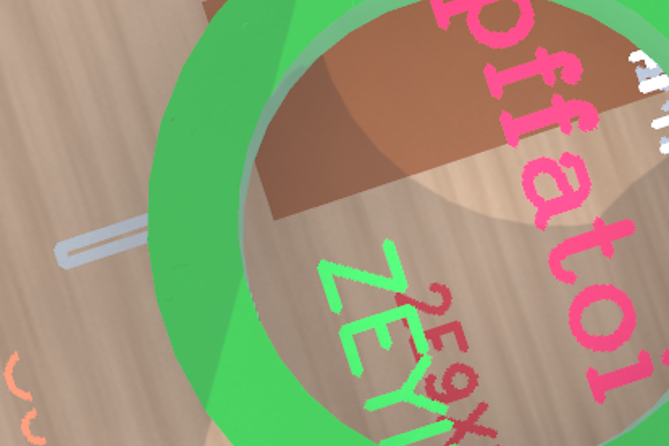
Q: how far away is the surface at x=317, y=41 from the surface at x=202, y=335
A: 4.9 cm
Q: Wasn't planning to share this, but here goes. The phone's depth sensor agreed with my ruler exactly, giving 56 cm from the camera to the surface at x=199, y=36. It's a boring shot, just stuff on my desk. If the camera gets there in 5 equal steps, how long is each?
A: 11.2 cm
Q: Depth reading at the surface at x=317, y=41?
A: 54.1 cm
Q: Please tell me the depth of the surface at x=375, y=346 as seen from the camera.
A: 55.5 cm
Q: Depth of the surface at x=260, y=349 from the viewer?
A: 53 cm
